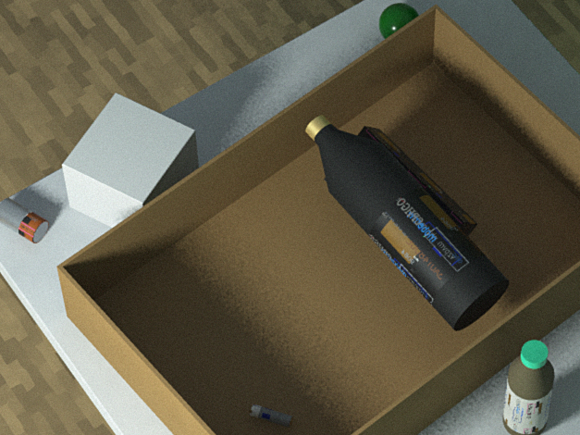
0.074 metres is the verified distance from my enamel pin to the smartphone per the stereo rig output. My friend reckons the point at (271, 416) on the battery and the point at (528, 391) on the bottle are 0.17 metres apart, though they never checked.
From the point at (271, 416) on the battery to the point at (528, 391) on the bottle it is 0.32 metres.
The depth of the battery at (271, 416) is 2.74 metres.
